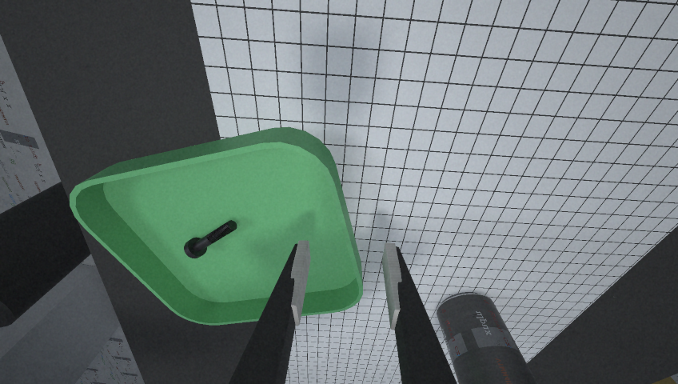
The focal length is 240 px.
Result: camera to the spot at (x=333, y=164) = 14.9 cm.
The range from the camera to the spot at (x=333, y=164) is 14.9 cm.
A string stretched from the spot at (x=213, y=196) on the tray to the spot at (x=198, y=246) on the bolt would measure 4.2 cm.
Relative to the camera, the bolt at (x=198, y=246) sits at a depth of 18.1 cm.
